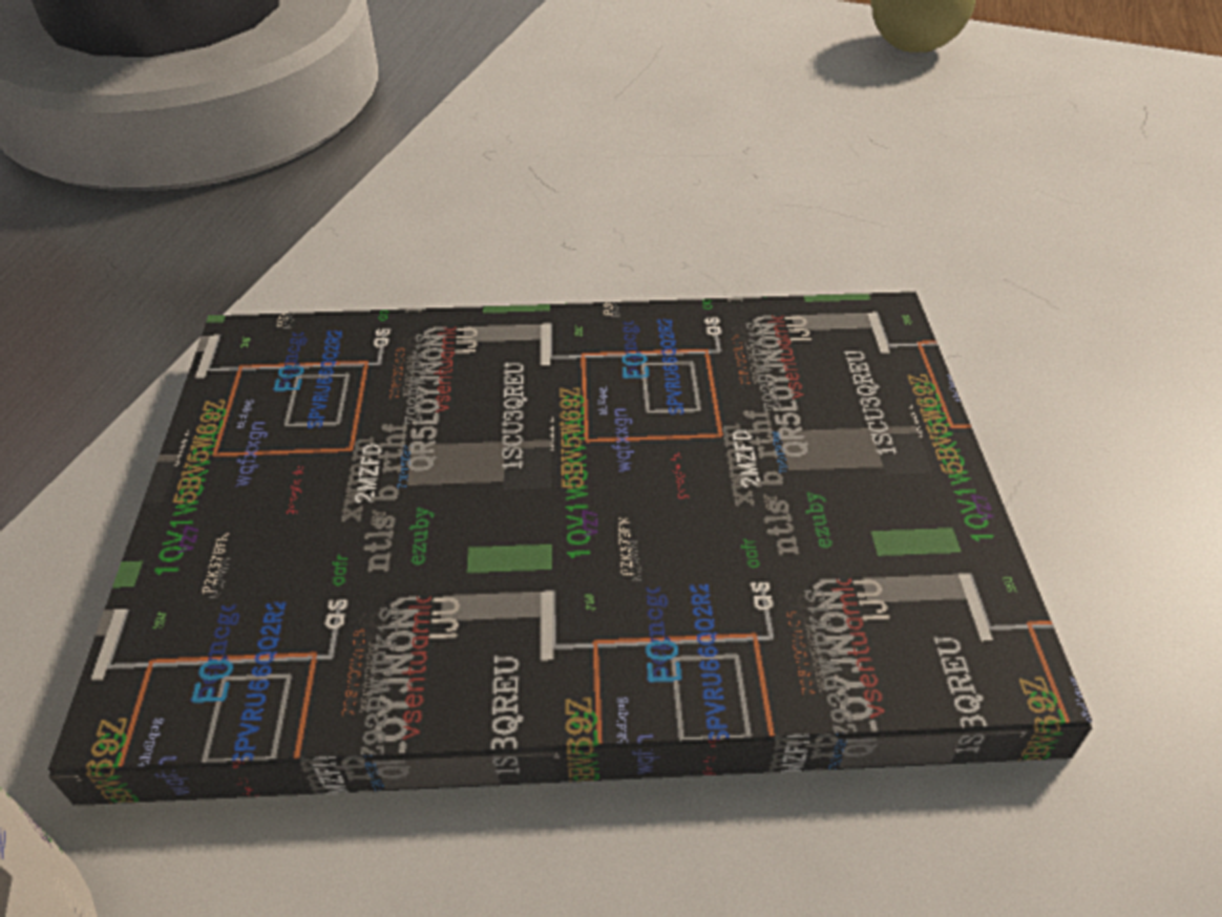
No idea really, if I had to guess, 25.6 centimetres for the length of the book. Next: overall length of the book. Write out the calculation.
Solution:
Distance: about 22.5 cm
Edge pixels: (120, 561), (1009, 519)
Apparent size = sqrt((1009 - 120)^2 + (561 - 519)^2) = 890 px
Focal length: about 1020 px
True size = distance * apparent size / focal length = 22.5 * 890 / 1020 = 19.6 cm
